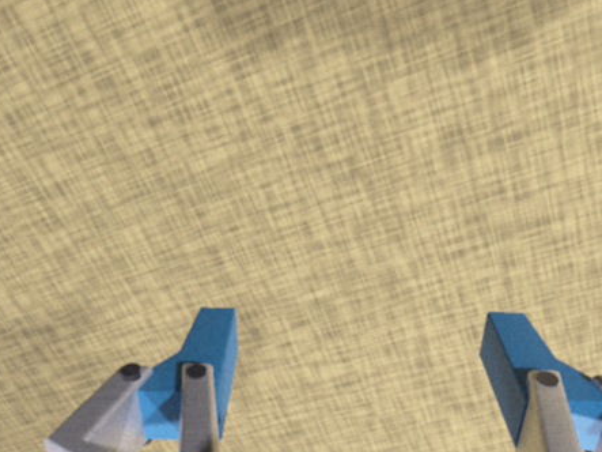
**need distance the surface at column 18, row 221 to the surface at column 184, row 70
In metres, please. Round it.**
roughly 0.13 meters

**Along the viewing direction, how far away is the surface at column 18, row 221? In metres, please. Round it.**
roughly 0.31 meters

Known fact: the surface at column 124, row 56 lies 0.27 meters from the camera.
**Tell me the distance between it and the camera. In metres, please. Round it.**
0.27 meters

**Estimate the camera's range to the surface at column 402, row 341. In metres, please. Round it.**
roughly 0.34 meters

